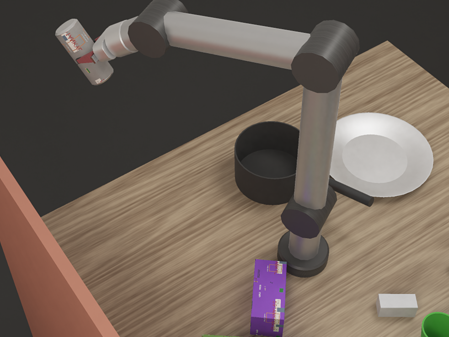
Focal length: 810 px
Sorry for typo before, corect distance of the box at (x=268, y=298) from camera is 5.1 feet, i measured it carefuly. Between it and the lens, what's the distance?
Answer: 5.1 feet from the camera.
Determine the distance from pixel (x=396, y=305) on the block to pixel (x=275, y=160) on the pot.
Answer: I get 1.5 feet.
